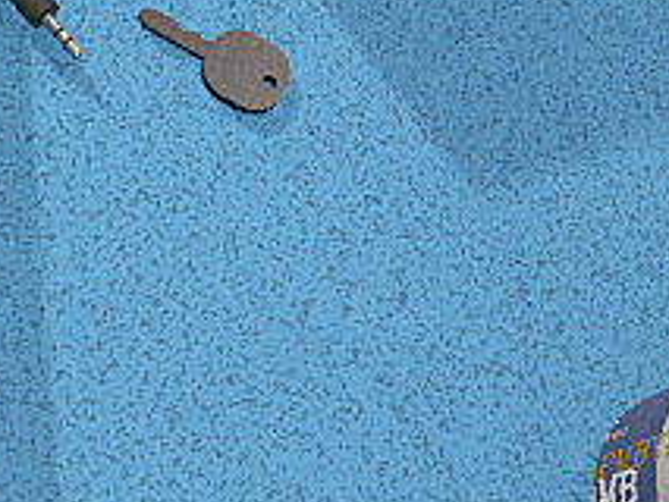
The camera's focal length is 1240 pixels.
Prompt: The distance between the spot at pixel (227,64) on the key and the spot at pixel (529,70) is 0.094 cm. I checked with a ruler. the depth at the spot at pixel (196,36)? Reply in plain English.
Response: Roughly 0.327 meters.

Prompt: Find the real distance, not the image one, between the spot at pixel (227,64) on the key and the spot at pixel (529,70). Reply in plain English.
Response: Roughly 0.094 meters. The 0.094 cm figure must have the wrong number or unit.

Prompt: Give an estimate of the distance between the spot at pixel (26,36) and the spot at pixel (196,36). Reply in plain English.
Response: Around 0.046 meters.

